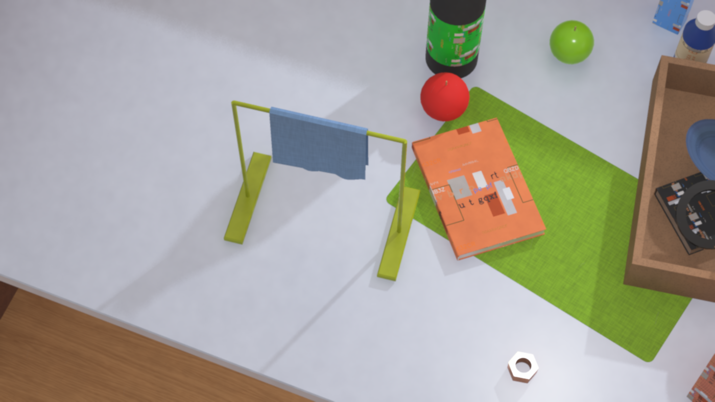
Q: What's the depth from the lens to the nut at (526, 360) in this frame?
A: 6.5 ft
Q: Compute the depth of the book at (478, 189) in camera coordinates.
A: 6.9 ft
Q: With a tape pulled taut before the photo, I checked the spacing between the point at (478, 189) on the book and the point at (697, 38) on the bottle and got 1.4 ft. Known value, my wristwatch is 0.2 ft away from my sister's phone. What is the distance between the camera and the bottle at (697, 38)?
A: 6.9 ft
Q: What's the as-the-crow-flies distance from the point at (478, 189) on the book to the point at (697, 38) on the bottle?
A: 1.4 ft
